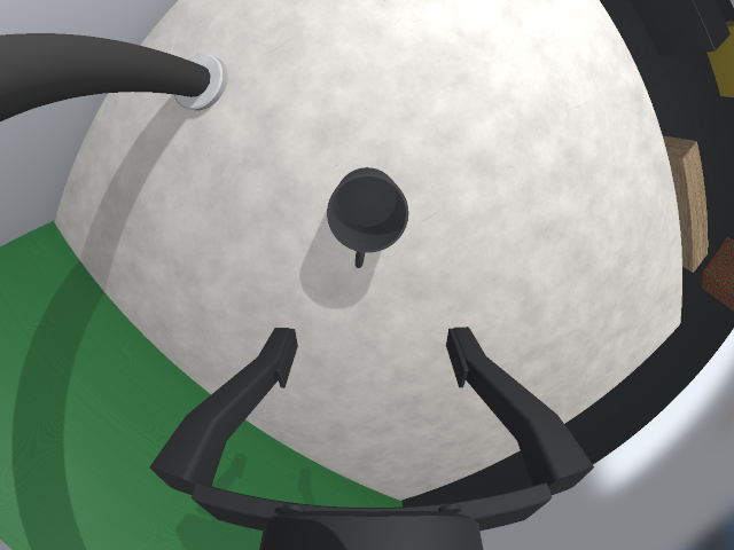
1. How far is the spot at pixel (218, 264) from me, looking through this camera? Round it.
45 centimeters
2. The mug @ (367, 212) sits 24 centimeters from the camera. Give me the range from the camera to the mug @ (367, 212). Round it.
24 centimeters
